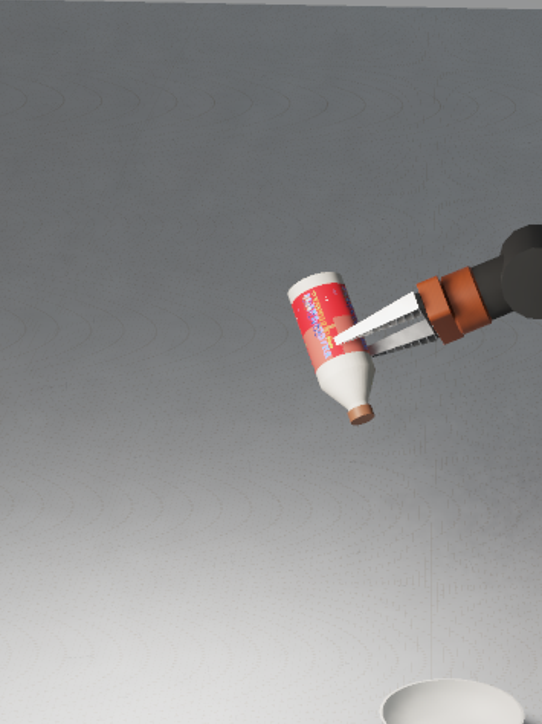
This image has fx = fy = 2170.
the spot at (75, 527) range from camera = 9.9 feet
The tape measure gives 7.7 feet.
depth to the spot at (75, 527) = 7.7 feet
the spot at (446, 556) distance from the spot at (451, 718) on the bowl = 1.2 feet
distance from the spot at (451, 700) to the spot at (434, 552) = 1.2 feet
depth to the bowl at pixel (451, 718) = 6.4 feet
